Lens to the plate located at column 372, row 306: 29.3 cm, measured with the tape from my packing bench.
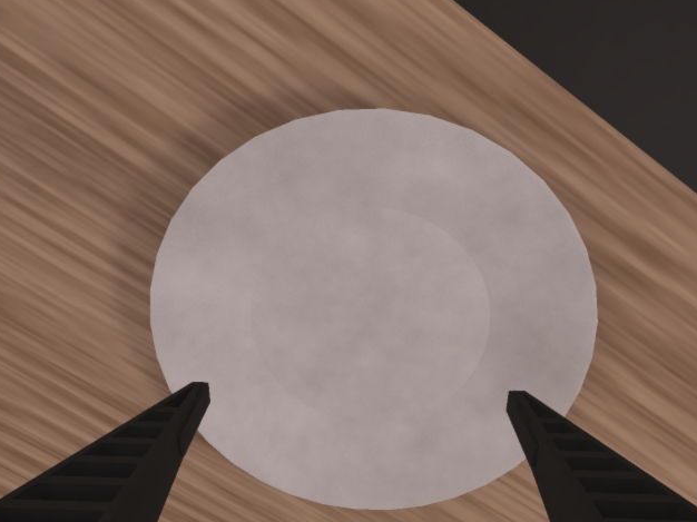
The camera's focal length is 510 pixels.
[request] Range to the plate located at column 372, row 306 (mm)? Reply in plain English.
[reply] It's 293 mm, as stated.
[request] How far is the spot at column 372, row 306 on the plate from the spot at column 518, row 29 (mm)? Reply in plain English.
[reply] 787 mm
